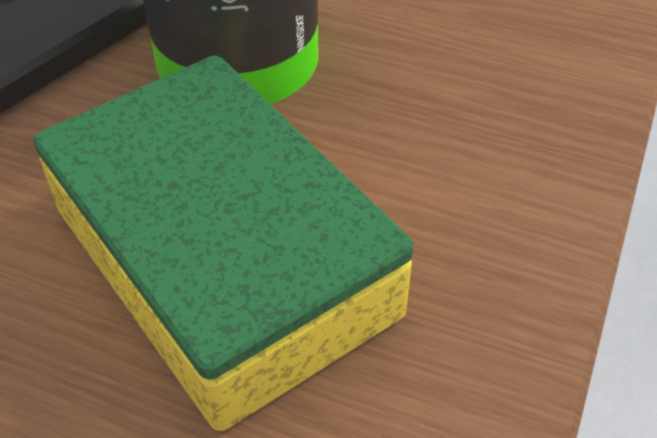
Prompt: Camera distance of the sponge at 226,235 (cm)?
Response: 20.4 centimetres

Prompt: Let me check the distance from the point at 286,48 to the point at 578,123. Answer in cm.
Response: 9.5 centimetres

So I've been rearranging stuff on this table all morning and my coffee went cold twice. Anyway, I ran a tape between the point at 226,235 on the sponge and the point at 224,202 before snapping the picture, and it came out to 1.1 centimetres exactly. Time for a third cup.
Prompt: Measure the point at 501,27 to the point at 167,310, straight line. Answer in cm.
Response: 18.3 centimetres

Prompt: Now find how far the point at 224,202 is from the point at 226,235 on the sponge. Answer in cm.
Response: 1.1 centimetres

